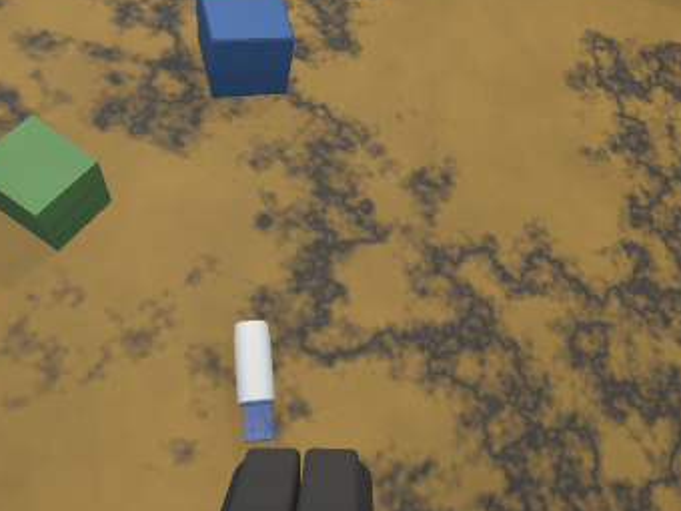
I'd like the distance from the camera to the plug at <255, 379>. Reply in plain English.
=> Around 218 millimeters.
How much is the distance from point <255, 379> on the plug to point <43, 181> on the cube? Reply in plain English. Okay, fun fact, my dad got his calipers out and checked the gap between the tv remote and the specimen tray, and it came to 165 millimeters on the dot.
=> My estimate is 112 millimeters.
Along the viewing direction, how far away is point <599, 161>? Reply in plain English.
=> It's 329 millimeters away.
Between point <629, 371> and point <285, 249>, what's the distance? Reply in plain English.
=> approx 189 millimeters
